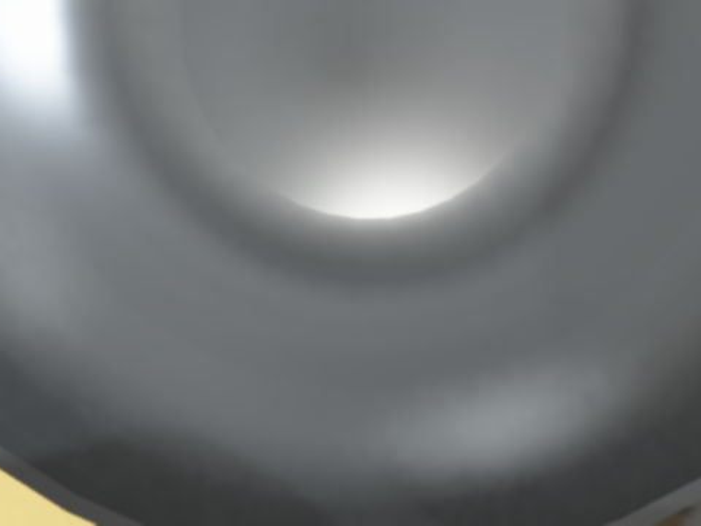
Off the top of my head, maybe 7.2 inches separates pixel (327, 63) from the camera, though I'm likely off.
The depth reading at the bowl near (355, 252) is 4.7 inches.
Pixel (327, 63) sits 4.4 inches from the camera.
